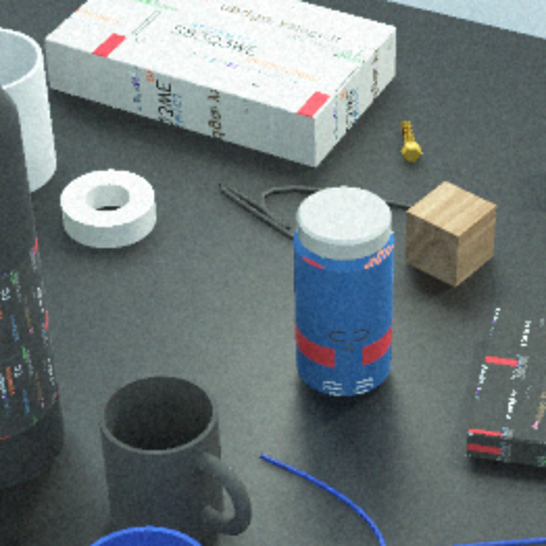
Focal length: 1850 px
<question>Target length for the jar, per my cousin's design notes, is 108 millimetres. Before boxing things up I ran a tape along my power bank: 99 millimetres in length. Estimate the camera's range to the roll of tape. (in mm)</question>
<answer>Along the camera's viewing axis, the roll of tape is 1264 mm out.</answer>
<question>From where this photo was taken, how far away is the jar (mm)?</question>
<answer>The jar is at a depth of 1103 mm.</answer>
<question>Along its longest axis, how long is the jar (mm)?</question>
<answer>The longest visible dimension of the jar is 130 mm.</answer>
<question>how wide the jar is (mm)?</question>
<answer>For the jar, the width is 59 mm.</answer>
